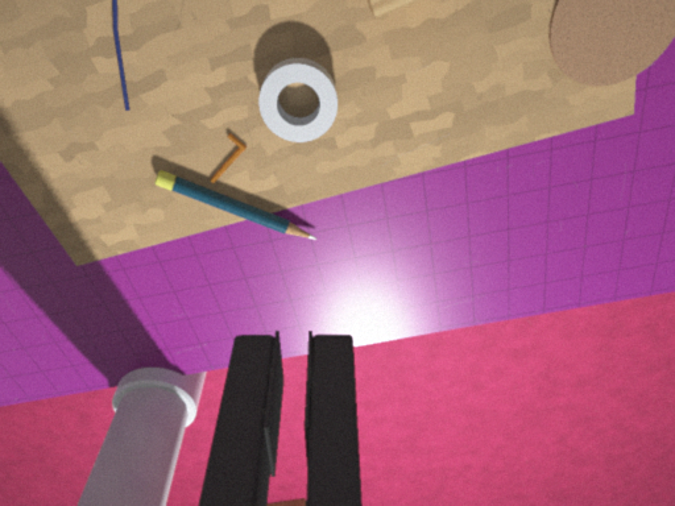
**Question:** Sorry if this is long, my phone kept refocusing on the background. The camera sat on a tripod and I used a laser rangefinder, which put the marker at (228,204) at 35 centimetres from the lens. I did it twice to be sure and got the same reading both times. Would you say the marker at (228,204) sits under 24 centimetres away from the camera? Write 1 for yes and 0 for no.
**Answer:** 0

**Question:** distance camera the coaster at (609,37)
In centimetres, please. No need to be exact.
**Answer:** 30 centimetres

